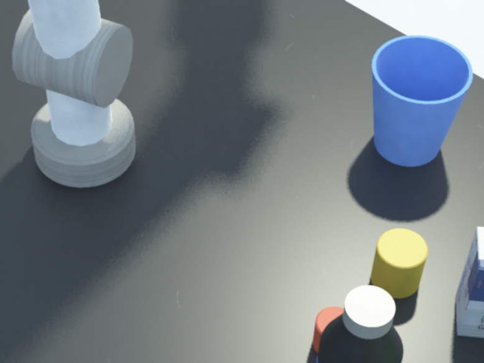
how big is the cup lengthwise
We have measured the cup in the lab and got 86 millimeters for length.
86 millimeters

